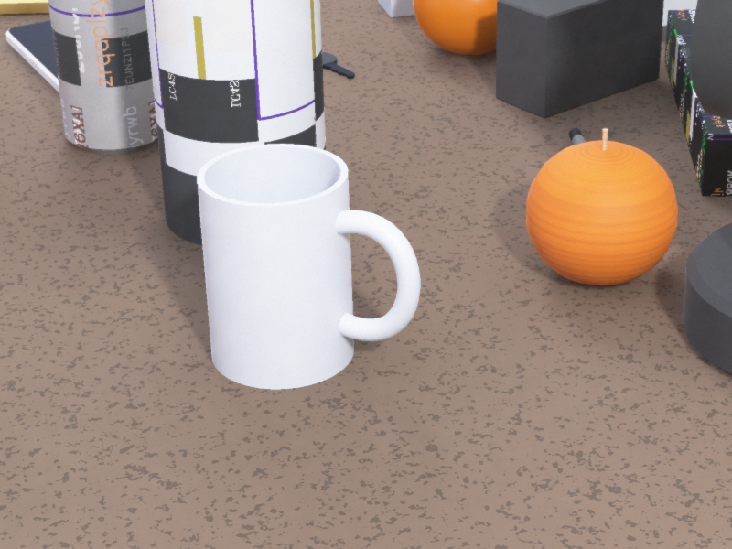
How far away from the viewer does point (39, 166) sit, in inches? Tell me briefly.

It's roughly 36.3 inches from the lens.

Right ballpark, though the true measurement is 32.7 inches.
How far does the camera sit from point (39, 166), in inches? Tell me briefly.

That's 32.7 inches.

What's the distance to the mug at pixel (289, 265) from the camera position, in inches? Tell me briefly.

The depth is 23.8 inches.

